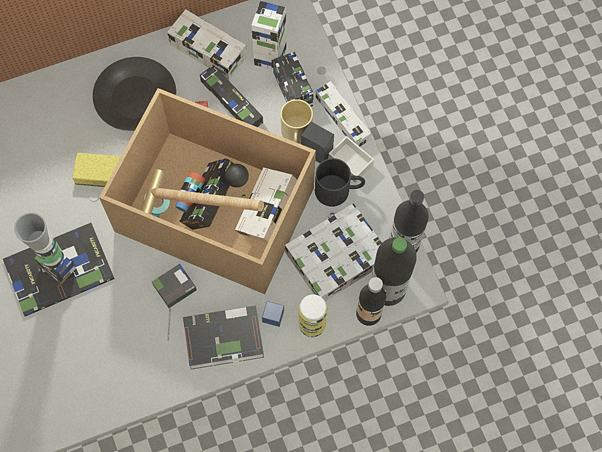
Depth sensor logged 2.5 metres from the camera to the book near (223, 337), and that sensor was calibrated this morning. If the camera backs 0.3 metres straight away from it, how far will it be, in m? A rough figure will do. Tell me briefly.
Going by the figure you gave, it's 2.8 metres.
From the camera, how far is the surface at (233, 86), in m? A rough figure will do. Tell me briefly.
The surface at (233, 86) is at a depth of 2.7 metres.
